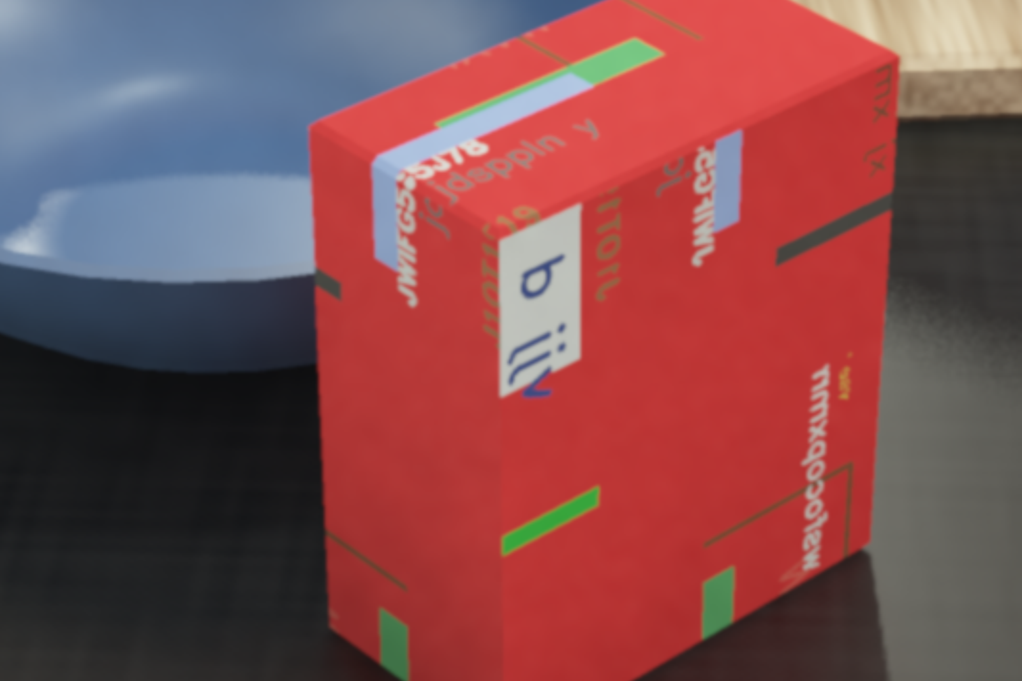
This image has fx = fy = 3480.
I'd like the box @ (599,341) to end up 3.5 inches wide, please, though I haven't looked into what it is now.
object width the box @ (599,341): 2.8 inches
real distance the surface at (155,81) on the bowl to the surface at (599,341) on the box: 6.3 inches
